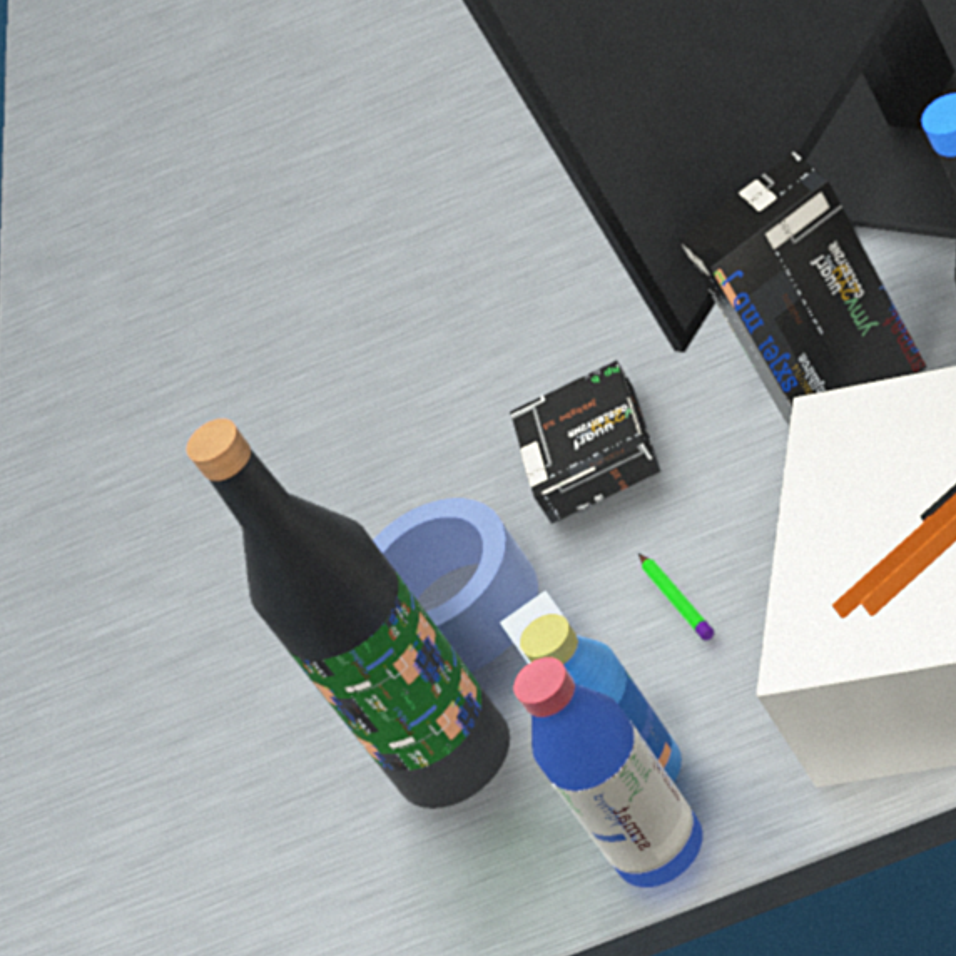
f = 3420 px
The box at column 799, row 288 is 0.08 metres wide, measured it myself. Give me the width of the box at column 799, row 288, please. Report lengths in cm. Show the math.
Real size ~ 8.0 cm (as stated)
No estimate is needed, so the answer is 8.0 cm.
